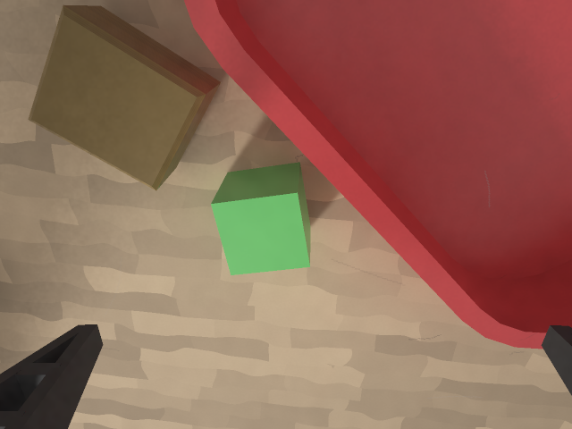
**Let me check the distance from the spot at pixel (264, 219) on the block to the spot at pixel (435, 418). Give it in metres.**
0.138 m.

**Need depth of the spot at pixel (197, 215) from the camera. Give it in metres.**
0.142 m.

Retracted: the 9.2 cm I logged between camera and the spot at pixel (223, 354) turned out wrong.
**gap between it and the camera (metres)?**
0.172 m.

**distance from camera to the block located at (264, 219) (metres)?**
0.113 m.

